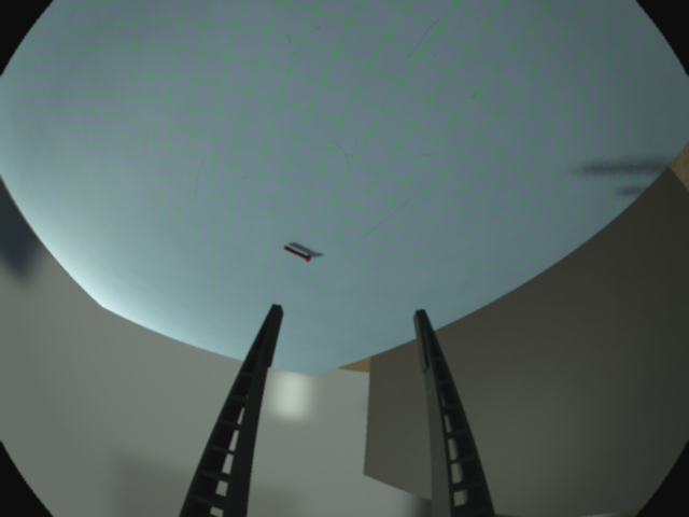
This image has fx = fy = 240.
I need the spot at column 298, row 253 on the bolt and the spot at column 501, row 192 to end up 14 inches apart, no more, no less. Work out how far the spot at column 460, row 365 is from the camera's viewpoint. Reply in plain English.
Around 22 inches.

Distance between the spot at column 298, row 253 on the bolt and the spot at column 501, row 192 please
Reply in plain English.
The distance is about 6.7 inches.

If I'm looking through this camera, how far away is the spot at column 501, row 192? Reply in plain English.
It's about 5.5 inches away.

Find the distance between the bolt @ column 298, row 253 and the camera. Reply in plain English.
The camera is 8.2 inches from the bolt @ column 298, row 253.

